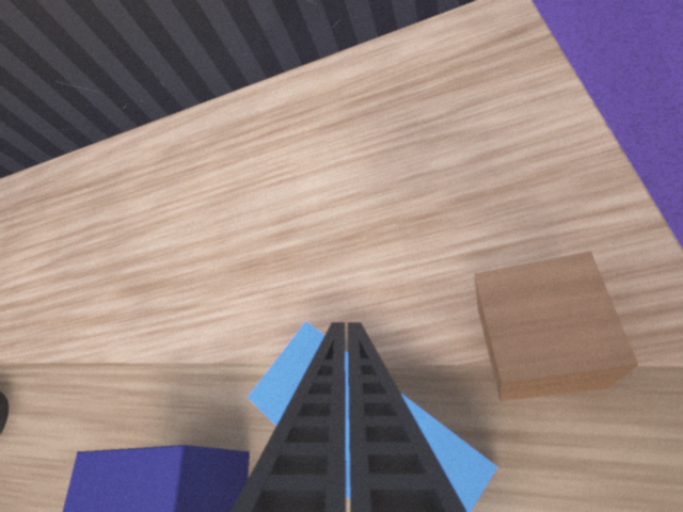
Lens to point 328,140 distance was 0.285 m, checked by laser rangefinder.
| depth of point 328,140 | 0.285 m |
